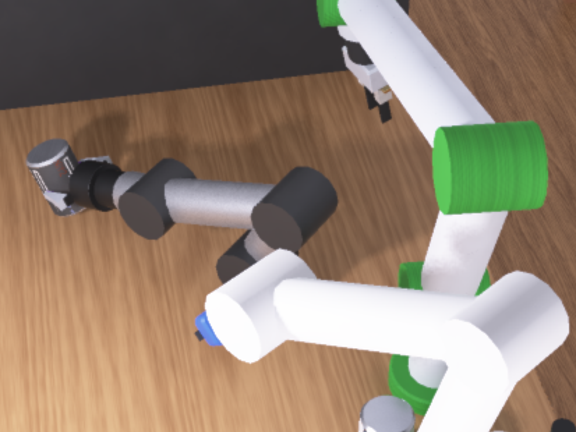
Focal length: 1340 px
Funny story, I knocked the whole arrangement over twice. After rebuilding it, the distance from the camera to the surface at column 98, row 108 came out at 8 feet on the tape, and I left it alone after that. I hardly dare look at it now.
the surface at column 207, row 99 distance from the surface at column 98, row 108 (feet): 0.6
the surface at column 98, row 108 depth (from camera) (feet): 8
